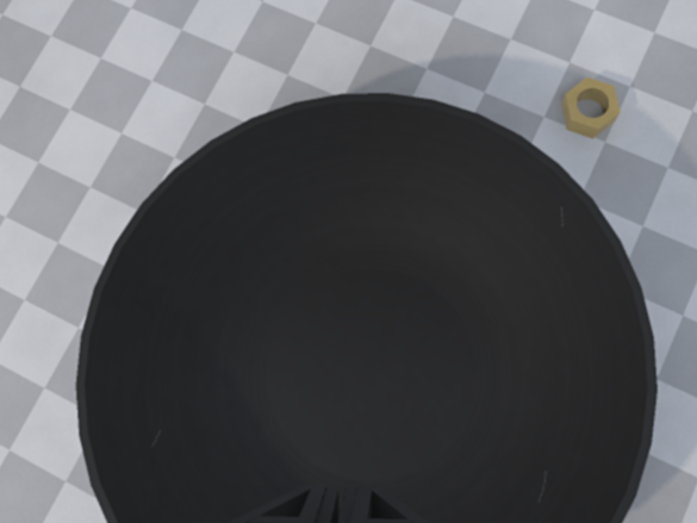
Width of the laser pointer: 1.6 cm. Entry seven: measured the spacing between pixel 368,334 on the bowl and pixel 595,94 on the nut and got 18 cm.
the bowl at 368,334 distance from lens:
37.5 cm
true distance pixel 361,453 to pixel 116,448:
11.7 cm
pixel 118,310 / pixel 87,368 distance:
3.1 cm
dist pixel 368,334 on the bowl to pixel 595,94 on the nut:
18 cm
